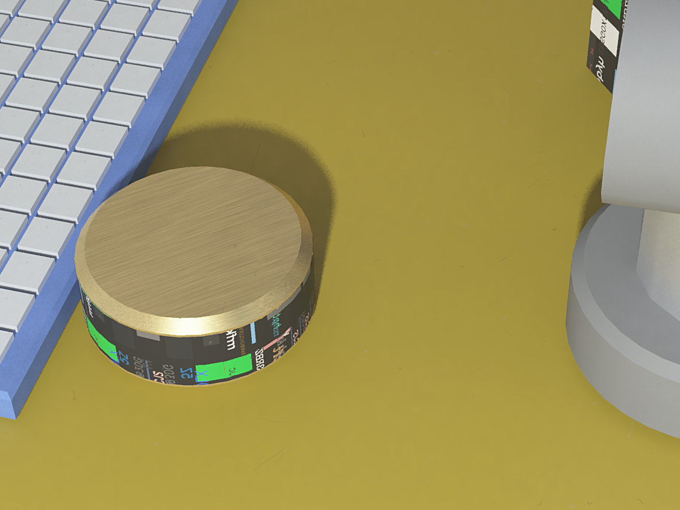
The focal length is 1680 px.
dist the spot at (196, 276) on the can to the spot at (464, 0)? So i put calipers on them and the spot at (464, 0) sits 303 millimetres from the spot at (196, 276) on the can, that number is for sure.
303 millimetres
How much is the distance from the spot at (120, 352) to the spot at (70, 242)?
78 millimetres
